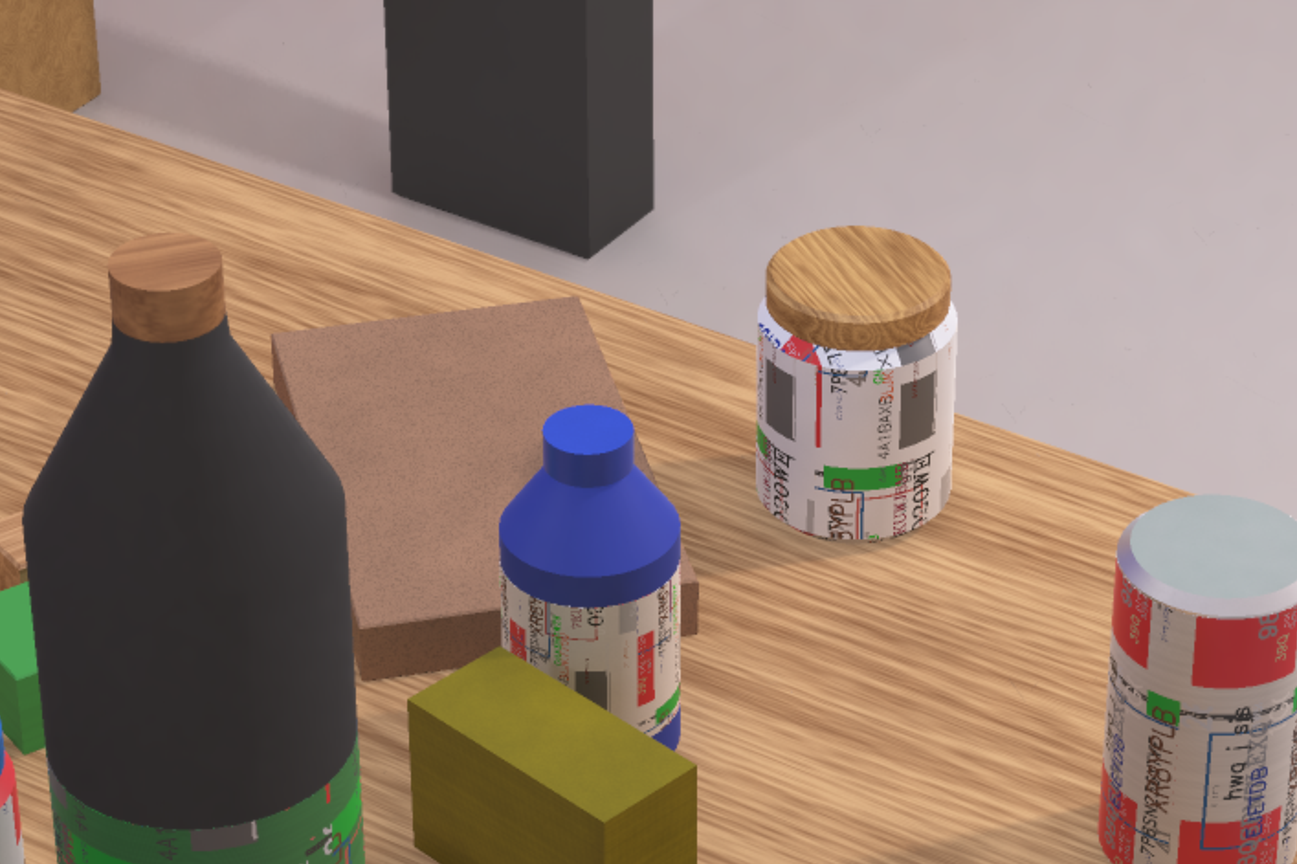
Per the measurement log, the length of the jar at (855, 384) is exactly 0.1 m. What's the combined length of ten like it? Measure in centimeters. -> It works out to 100 cm.
